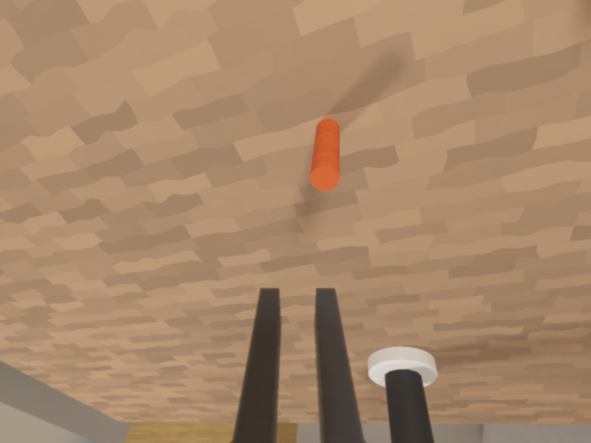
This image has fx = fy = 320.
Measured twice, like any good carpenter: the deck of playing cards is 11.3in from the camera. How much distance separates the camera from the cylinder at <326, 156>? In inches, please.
7.1in
